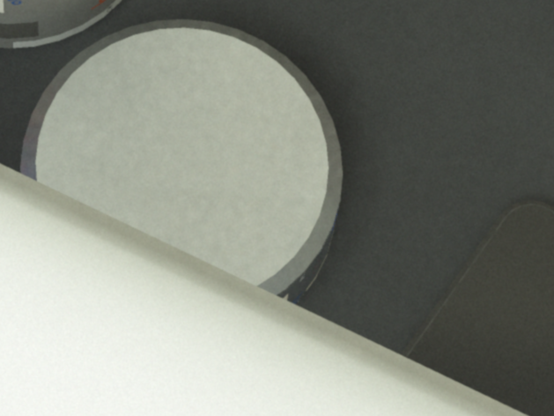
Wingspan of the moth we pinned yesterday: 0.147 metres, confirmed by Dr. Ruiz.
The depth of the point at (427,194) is 1.01 metres.
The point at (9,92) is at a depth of 1.013 metres.
